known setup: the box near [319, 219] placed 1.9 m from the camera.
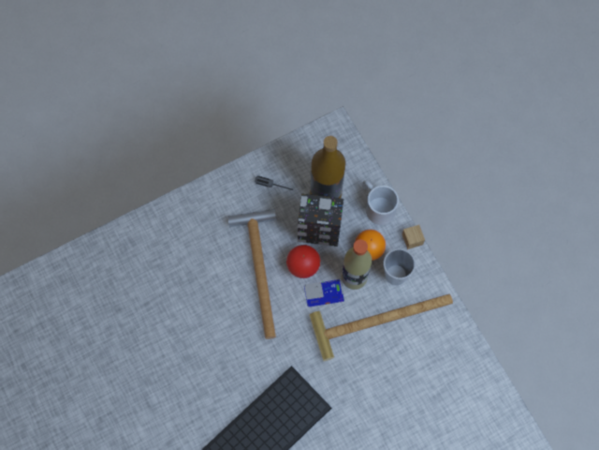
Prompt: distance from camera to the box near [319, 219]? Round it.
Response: 1.9 m.

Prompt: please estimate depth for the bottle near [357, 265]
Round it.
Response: Approx. 1.9 m.

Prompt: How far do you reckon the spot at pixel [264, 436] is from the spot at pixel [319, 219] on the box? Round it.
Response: Approx. 0.4 m.

